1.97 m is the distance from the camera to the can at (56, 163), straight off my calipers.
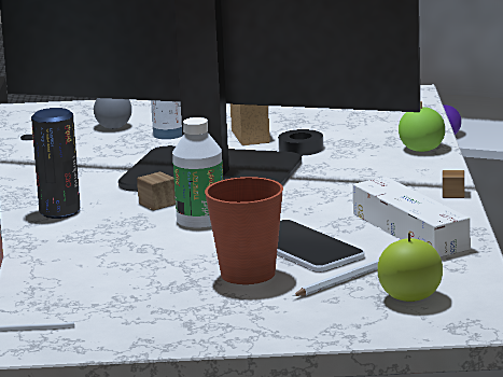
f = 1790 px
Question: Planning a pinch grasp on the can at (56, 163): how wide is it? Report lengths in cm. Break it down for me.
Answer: Depth ≈ 197.0 cm (given)
Opposite edges: (36, 164), (75, 161)
Size in the image = √((75 − 36)² + (164 − 161)²) = 39 px
Real size = depth × size in the image / focal length = 197.0 × 39 / 1790 = 4.3 cm
